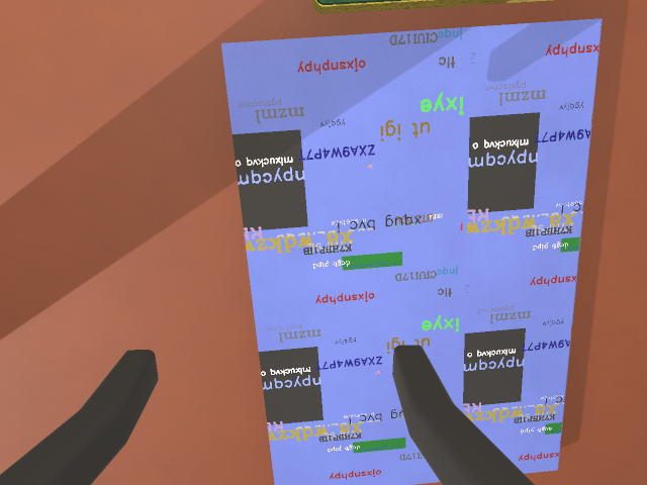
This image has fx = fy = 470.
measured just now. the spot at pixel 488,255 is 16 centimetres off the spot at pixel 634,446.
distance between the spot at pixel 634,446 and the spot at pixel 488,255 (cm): 16
